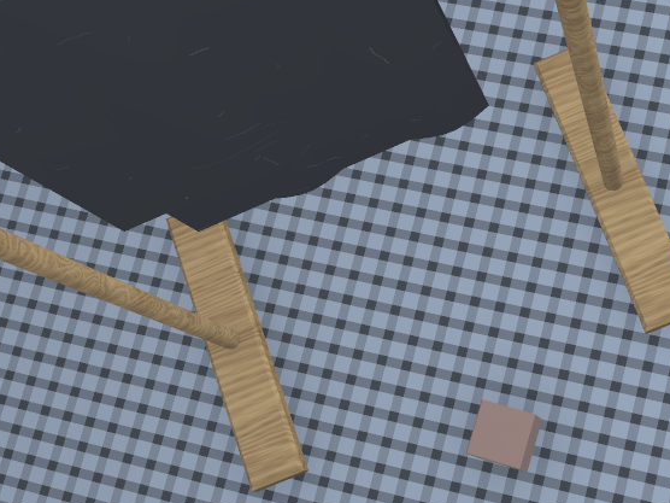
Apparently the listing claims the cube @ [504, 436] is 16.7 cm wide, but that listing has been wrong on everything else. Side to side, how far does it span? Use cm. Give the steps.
Depth ≈ 58.3 cm
Opposite edges: (473, 426), (533, 444)
Apparent span = √((533 - 473)² + (444 - 426)²) = 63 px
Focal length ≈ 1180 px
Actual span = depth · apparent span / focal length = 58.3 · 63 / 1180 = 3.1 cm
